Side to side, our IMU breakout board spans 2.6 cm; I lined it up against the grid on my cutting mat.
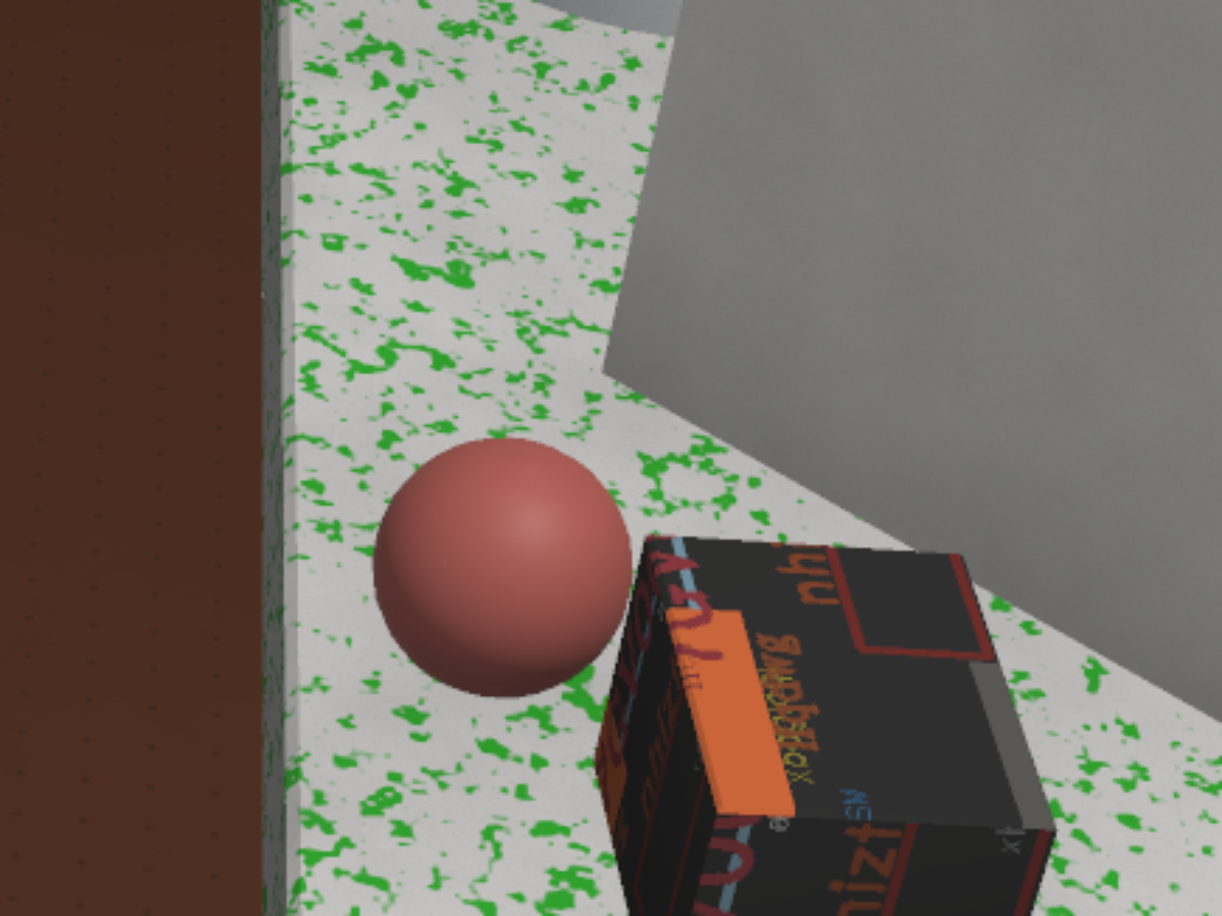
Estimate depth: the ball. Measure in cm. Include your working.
Physical span ≈ 4.1 cm
Endpoints: (375, 567), (630, 567)
Apparent span = 630 - 375 = 255 px
Focal length ≈ 4790 px
Distance = focal length · physical span / apparent span = 4790 · 4.1 / 255 = 77.0 cm
